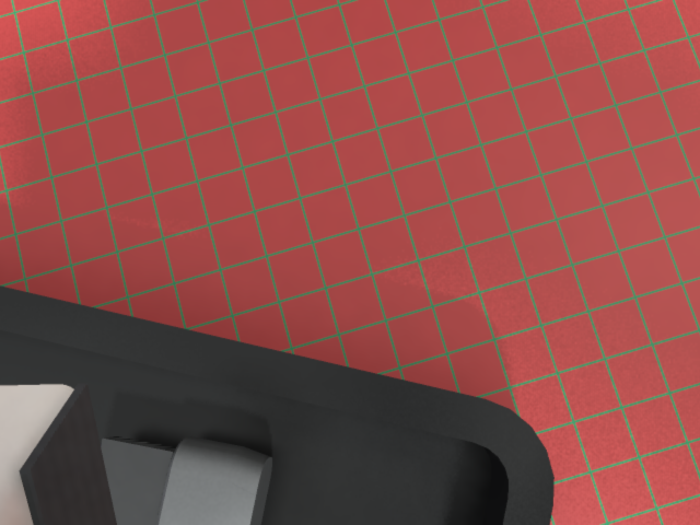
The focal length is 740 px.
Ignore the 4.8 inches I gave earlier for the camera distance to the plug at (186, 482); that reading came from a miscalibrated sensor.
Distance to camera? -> About 5.7 inches from the camera.
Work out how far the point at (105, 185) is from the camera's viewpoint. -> It's 6.9 inches away.
